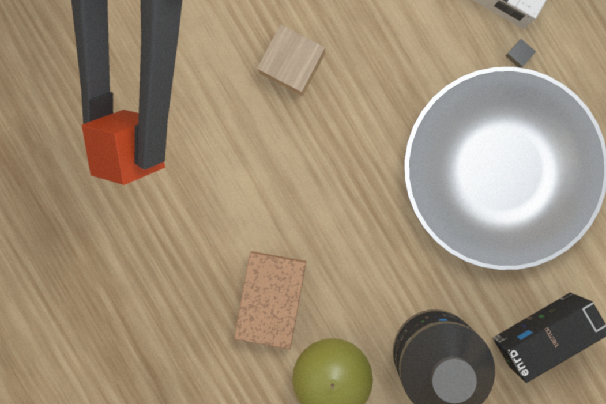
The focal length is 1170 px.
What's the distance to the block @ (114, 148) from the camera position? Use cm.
Depth: 72 cm.

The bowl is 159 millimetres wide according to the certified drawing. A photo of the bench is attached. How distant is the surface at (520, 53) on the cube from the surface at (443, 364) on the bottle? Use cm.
I get 27.8 cm.

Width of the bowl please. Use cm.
15.9 cm

